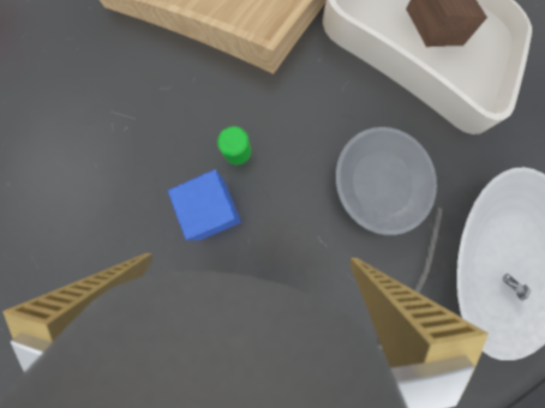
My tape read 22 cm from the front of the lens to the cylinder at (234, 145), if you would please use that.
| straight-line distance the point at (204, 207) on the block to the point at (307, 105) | 12.6 cm. |
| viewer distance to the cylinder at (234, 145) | 22 cm. |
